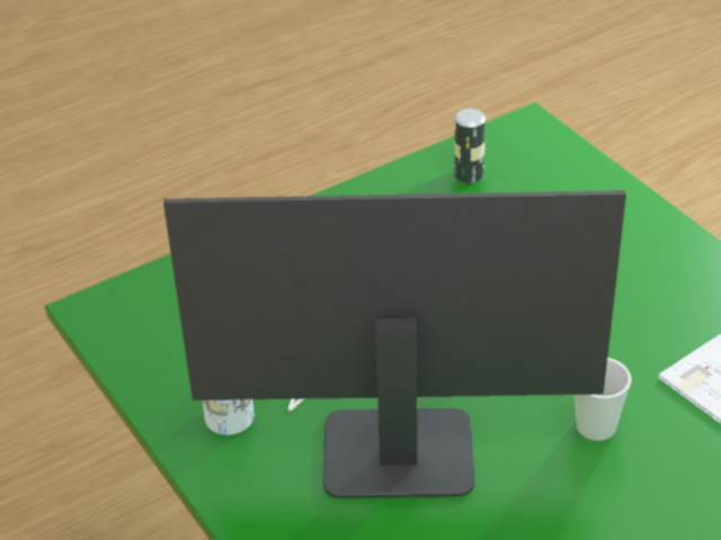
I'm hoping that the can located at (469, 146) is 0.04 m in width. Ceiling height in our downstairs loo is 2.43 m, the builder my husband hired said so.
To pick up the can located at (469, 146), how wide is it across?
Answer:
~0.05 m
